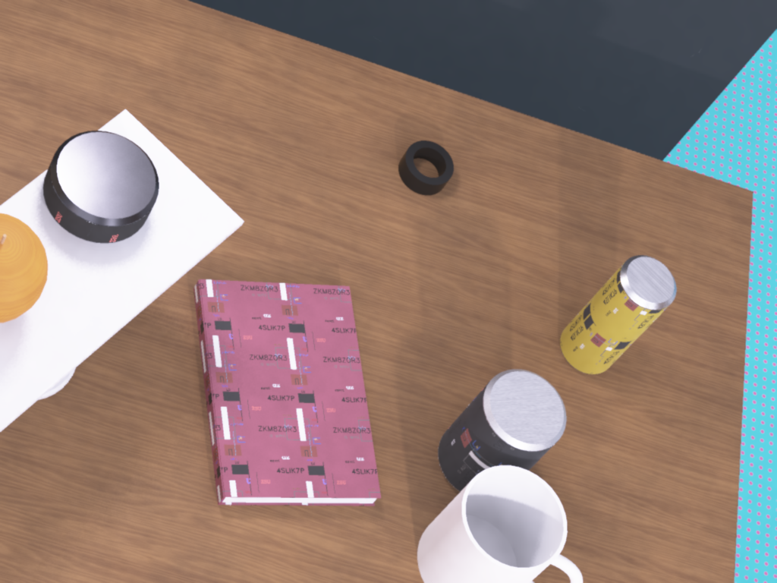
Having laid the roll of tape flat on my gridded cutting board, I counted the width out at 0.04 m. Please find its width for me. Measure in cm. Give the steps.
Real size ~ 4.0 cm, as given
Answer: 4.0 cm
